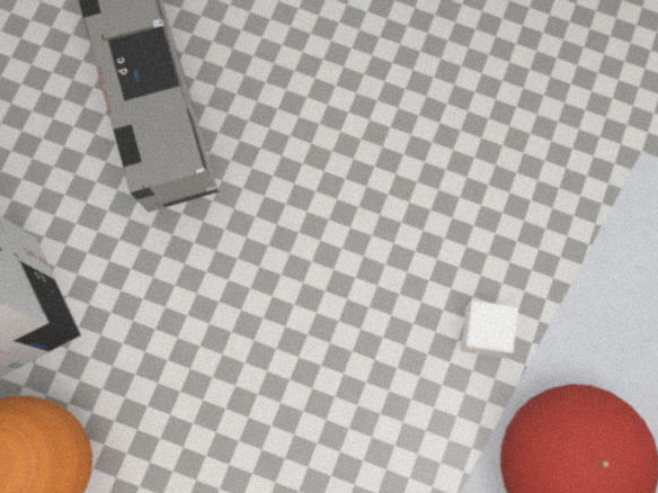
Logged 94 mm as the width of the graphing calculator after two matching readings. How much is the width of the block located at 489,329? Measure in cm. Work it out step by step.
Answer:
Distance ≈ 41.0 cm
Opposite edges: (465, 326), (515, 332)
Size in the image = √((515 - 465)² + (332 - 326)²) = 50 px
Focal length ≈ 770 px
Physical size = distance × size in the image / focal length = 41.0 × 50 / 770 = 2.7 cm
